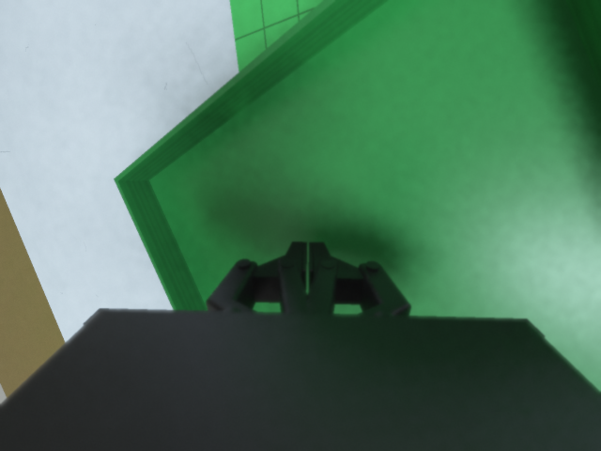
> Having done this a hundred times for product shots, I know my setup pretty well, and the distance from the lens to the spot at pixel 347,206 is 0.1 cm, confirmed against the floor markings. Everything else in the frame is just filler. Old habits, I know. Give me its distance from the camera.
About 0.105 m, going by the photo. Is 0.1 cm a typo?
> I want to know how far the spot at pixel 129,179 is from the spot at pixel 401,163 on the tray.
Roughly 0.143 m in a straight line.
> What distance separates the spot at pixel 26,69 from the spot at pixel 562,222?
Looks like 0.333 m.
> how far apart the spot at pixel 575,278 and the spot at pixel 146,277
0.228 m
